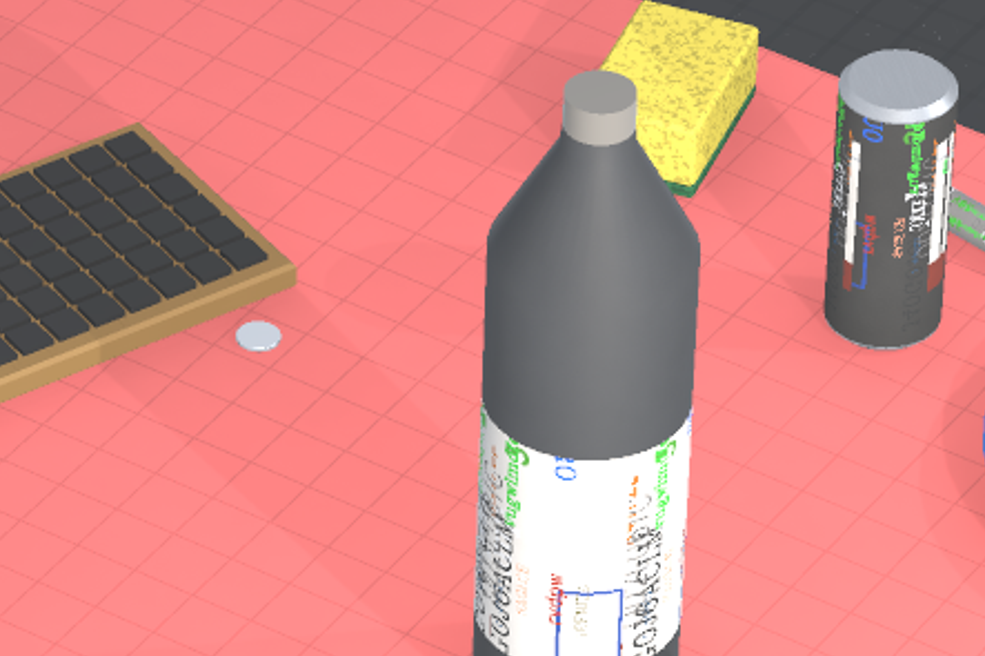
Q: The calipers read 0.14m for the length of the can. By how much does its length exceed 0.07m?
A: 0.07m
